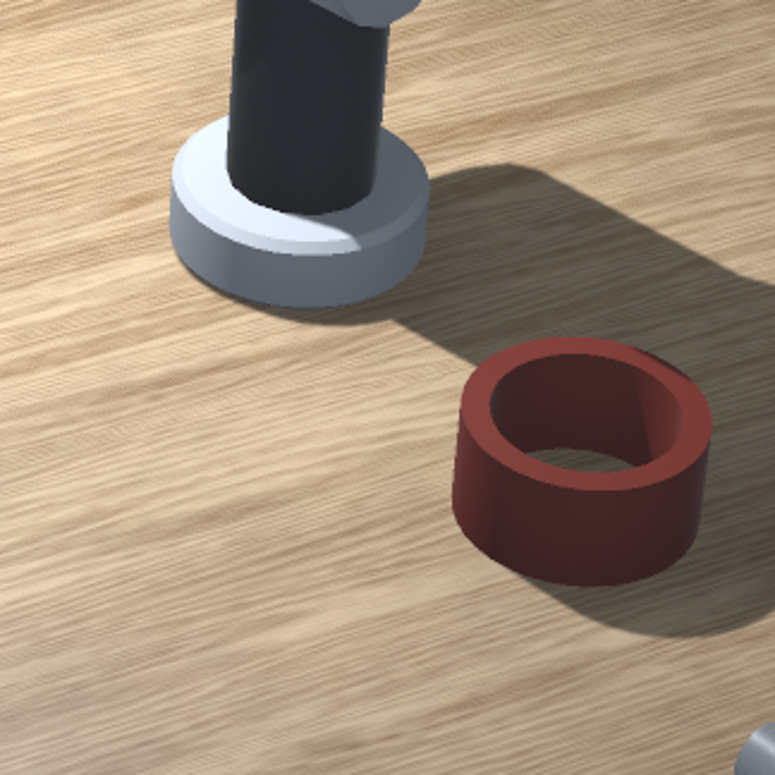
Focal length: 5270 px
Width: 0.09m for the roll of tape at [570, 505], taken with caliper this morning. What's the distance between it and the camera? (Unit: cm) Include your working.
Physical size = 9.0 cm, as given
Opposite edges: (458, 449), (703, 474)
Apparent size = √((703 − 458)² + (474 − 449)²) = 246 px
Distance = focal length × physical size ÷ apparent size = 5270 × 9.0 ÷ 246 = 192.8 cm
